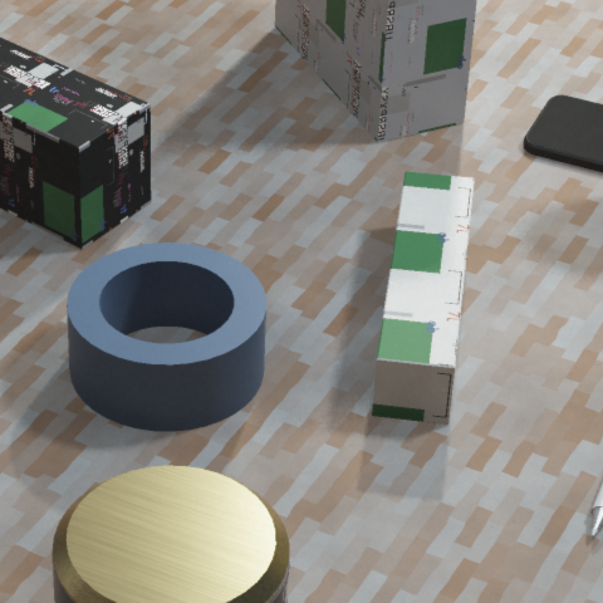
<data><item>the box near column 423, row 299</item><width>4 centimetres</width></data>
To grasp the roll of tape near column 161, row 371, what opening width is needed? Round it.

10 centimetres

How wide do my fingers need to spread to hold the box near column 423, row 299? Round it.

4 centimetres

